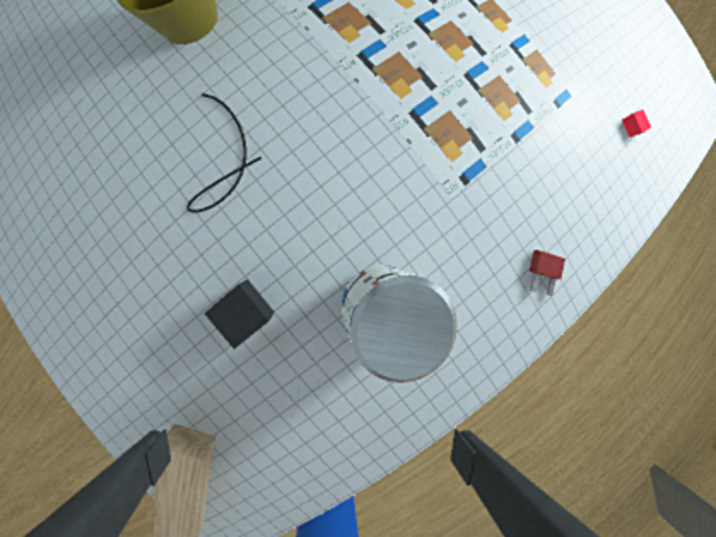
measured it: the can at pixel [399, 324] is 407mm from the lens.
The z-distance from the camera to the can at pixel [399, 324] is 407mm.
